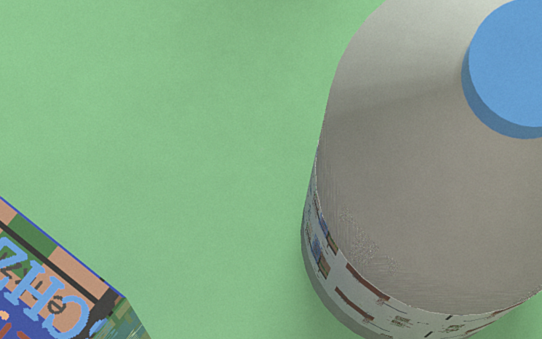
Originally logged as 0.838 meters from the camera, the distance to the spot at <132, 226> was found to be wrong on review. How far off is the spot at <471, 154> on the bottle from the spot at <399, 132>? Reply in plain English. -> The straight-line distance between the spot at <471, 154> on the bottle and the spot at <399, 132> is 0.025 meters.
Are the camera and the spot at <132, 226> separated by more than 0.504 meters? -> Yes
